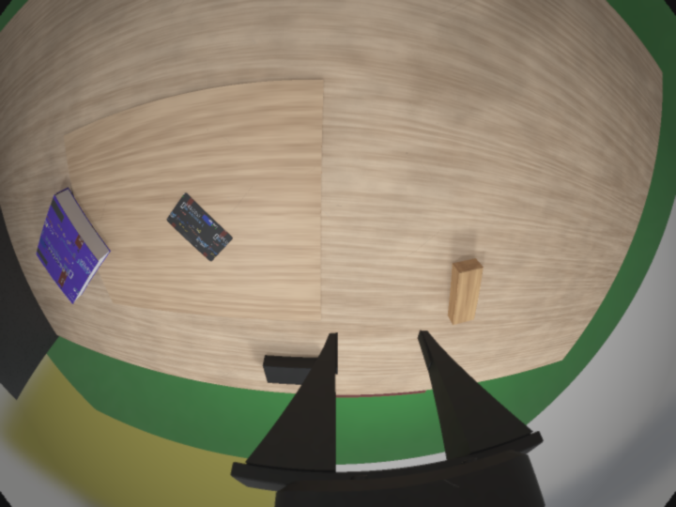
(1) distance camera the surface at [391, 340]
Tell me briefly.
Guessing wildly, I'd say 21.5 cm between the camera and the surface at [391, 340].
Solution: About 41 cm.
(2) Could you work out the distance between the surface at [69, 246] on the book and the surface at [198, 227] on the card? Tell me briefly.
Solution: 26.5 cm
